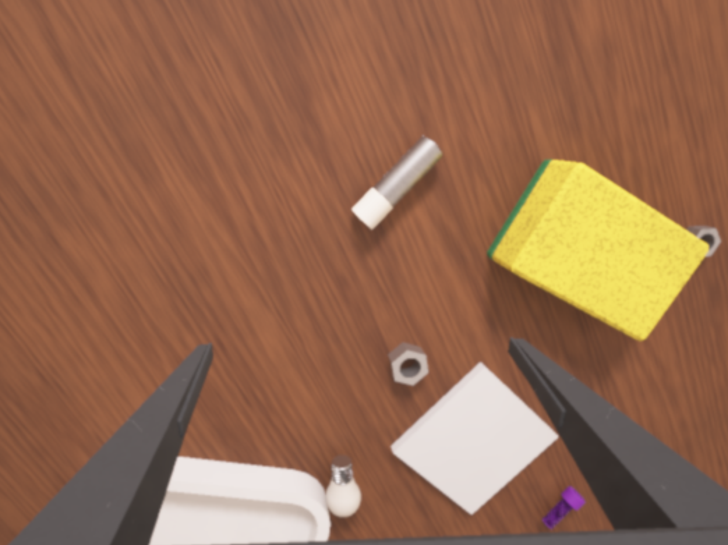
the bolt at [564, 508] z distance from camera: 31 centimeters
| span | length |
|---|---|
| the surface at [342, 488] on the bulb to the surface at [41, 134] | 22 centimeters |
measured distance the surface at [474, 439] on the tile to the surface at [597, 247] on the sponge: 12 centimeters
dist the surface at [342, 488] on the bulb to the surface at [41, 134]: 22 centimeters
